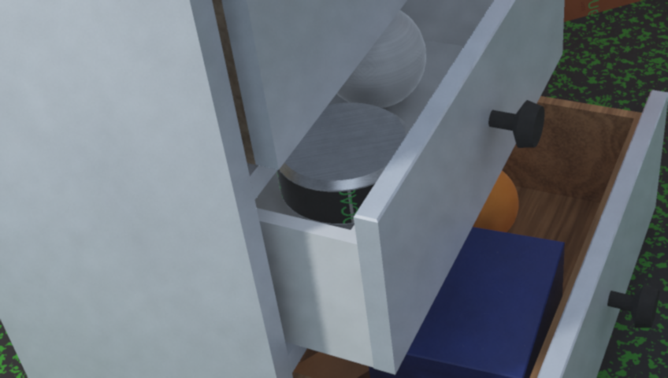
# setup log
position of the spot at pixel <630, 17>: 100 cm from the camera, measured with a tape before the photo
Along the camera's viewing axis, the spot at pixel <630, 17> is 100 cm out.
